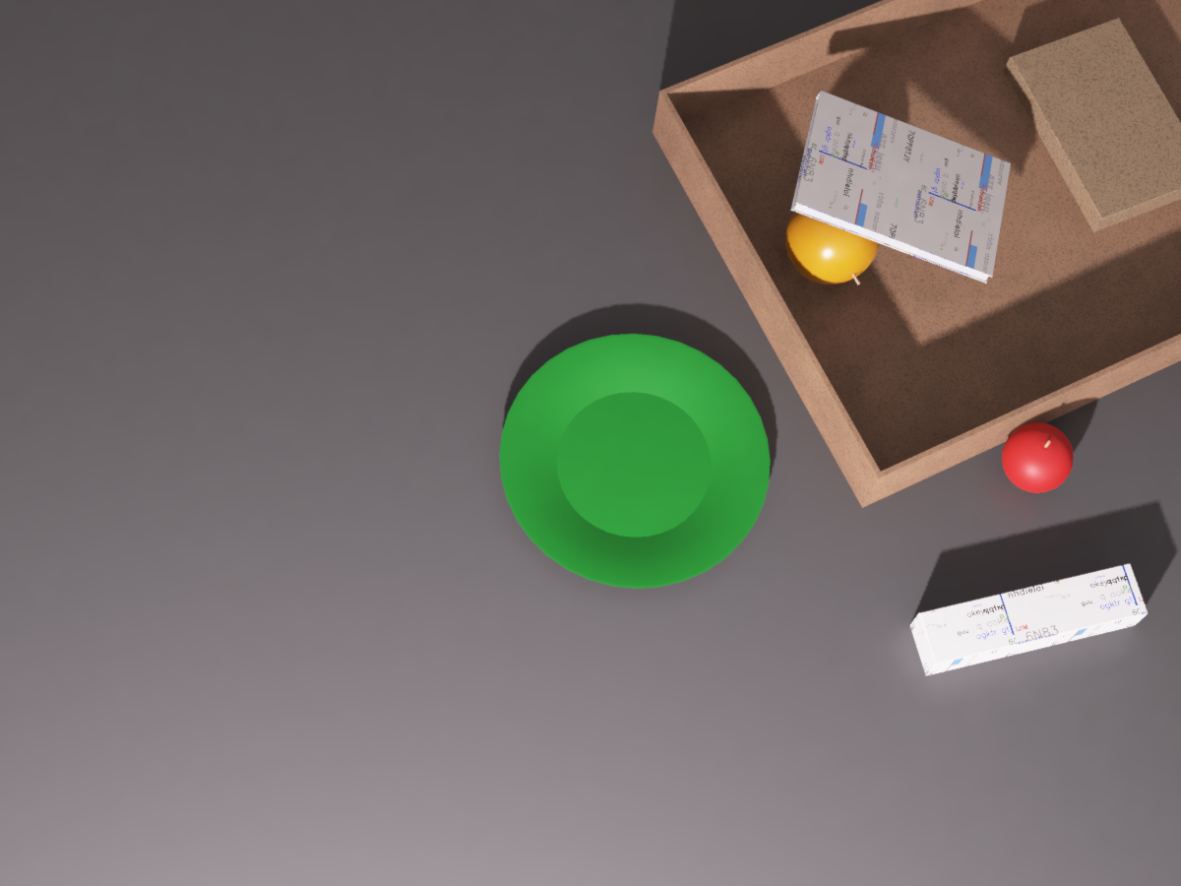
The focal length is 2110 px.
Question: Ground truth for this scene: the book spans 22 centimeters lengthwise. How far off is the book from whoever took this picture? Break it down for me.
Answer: Real size: about 22.0 cm (given)
Opposite edges: (804, 149), (1000, 223)
Size in pixels = sqrt((1000 - 804)^2 + (223 - 149)^2) = 210 px
Depth = focal length * real size / size in pixels = 2110 * 22.0 / 210 = 221.0 cm
